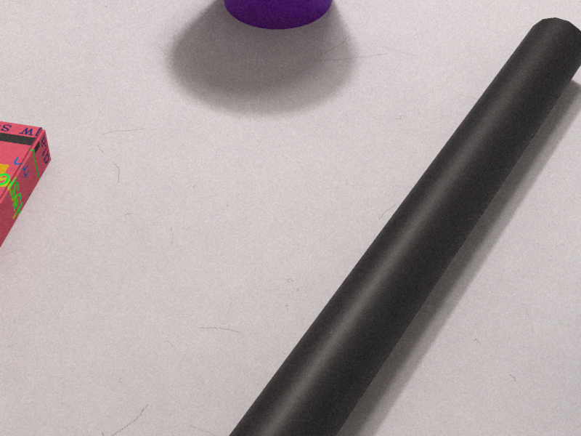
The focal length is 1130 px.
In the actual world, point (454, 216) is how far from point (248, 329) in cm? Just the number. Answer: 7.8
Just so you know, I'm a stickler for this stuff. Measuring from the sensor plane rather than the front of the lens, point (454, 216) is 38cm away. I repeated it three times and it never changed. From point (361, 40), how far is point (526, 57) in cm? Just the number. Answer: 8.2
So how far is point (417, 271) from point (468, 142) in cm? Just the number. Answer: 6.3
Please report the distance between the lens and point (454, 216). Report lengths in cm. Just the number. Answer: 38
